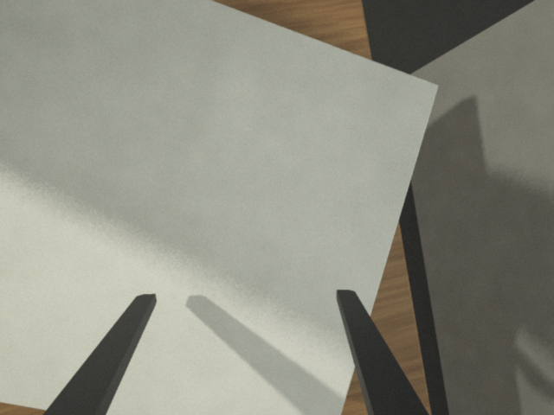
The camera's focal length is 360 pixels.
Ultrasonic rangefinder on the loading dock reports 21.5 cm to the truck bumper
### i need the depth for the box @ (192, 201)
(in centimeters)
~14.6 cm

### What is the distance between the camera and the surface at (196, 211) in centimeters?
~14.6 cm

